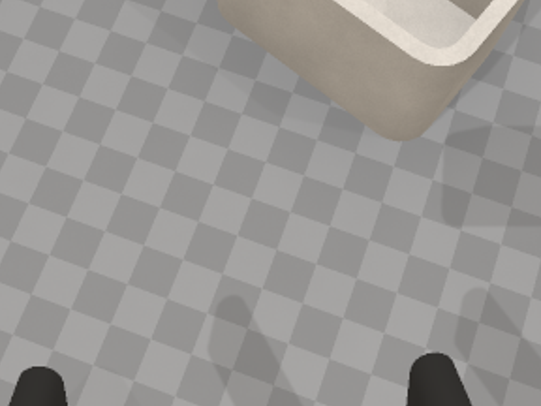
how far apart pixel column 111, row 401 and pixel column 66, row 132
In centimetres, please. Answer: ~9.1 centimeters
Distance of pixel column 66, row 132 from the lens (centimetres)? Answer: 25 centimeters, roughly.
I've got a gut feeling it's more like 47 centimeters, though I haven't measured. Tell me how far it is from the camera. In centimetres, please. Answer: The camera is 25 centimeters from pixel column 66, row 132.
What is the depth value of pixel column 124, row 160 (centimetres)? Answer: 24.8 centimeters or so.
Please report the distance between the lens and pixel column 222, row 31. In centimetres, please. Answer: Around 26.4 centimeters.
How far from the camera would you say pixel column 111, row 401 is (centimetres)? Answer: The depth is 22.4 centimeters.
